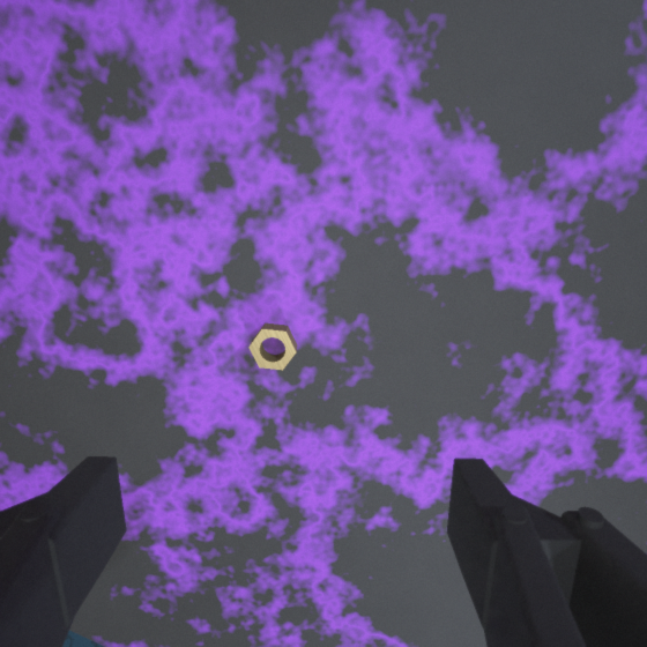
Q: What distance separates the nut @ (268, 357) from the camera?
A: about 291 millimeters
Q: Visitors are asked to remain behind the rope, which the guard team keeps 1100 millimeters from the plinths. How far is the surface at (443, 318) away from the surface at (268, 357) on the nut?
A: about 114 millimeters
